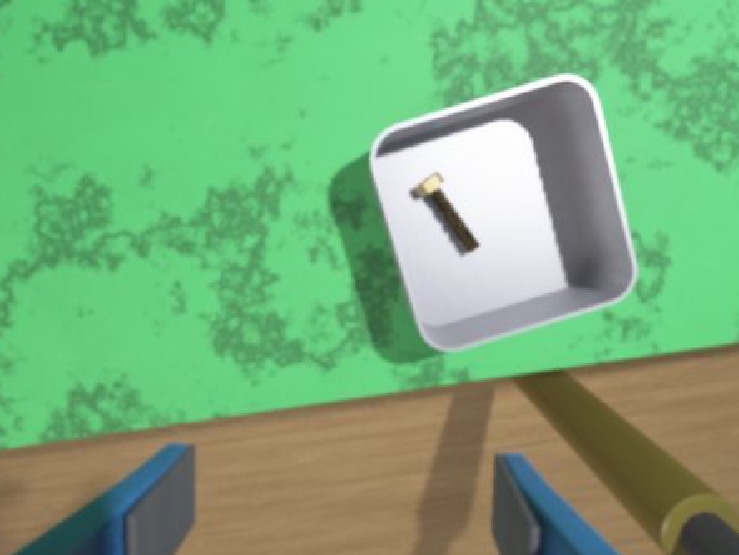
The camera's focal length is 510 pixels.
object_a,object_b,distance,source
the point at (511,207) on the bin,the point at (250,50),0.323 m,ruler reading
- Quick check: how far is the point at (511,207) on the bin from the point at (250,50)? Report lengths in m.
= 0.323
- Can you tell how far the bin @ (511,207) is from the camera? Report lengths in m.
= 0.549
